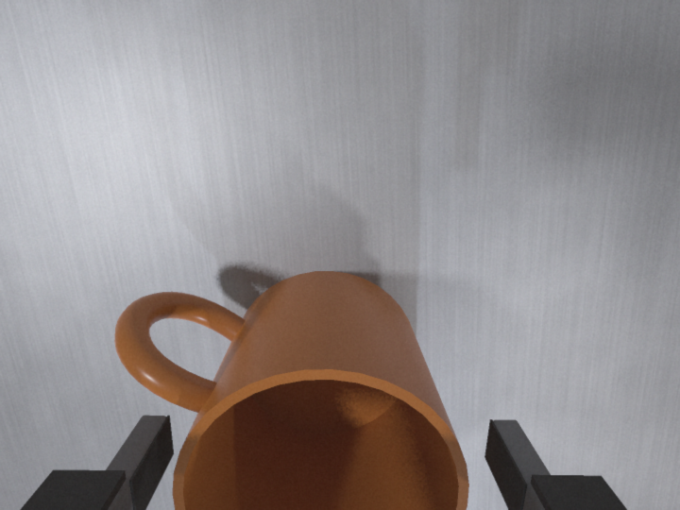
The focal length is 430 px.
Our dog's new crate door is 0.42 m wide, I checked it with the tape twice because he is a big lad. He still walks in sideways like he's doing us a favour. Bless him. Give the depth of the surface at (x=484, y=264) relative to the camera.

Along the camera's viewing axis, the surface at (x=484, y=264) is 0.187 m out.

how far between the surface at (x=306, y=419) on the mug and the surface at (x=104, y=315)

The direct distance between the surface at (x=306, y=419) on the mug and the surface at (x=104, y=315) works out to 0.104 m.

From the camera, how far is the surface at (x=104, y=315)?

The camera sees the surface at (x=104, y=315) at a depth of 0.19 m.

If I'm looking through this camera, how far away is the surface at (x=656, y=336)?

Seen from the camera, the surface at (x=656, y=336) lies at a depth of 0.198 m.

